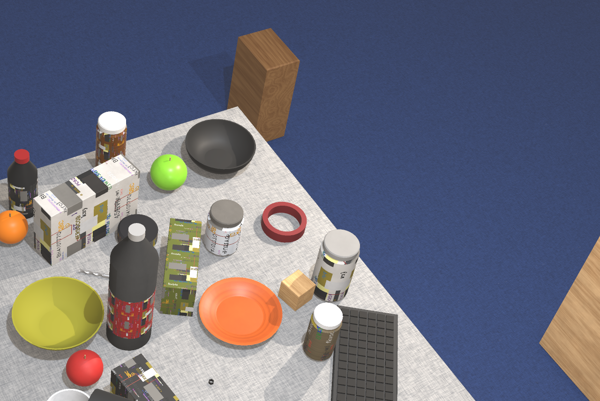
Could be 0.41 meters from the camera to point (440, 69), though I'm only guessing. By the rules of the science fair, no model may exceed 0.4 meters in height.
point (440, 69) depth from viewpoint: 4.22 meters
